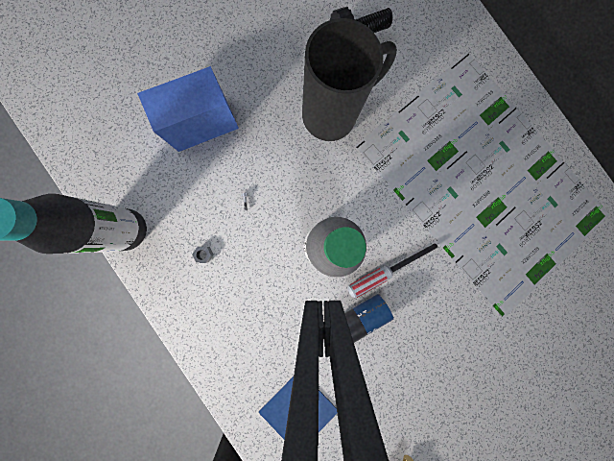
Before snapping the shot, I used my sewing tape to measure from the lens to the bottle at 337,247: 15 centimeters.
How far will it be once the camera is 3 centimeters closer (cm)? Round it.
12 centimeters.

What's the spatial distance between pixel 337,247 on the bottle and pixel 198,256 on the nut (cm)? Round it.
17 centimeters.

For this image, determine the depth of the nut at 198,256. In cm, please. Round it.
25 centimeters.

